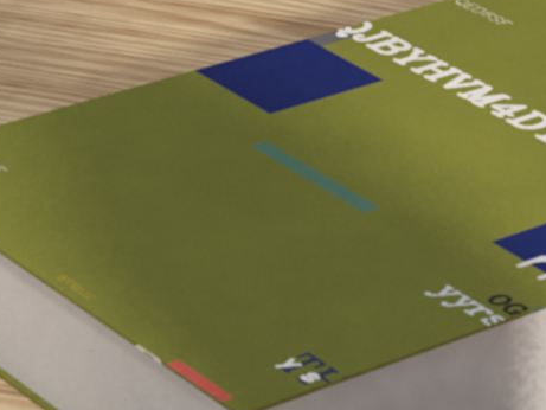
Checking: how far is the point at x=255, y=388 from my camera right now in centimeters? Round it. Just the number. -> 73
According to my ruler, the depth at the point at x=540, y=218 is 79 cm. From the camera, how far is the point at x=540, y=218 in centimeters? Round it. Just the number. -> 79
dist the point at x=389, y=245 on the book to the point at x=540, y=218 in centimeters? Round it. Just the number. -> 4
